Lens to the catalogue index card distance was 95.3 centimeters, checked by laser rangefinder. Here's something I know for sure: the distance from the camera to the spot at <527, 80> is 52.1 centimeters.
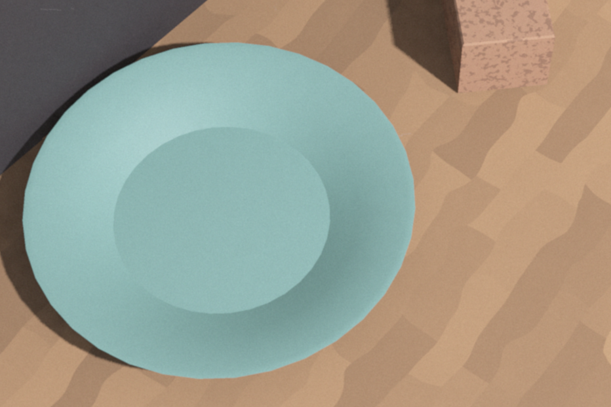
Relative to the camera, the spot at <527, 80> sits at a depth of 52.1 centimeters.
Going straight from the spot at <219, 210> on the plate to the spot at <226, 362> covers 5.9 centimeters.
